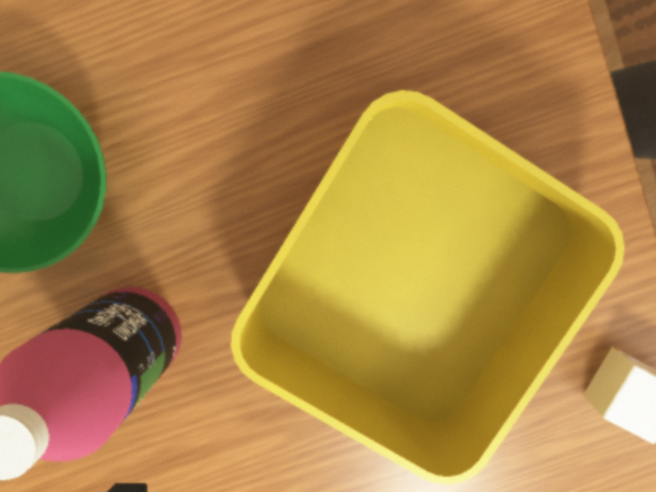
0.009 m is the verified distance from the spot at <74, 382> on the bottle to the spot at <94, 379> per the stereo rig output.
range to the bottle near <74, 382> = 0.3 m
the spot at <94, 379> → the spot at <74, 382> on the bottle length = 0.009 m
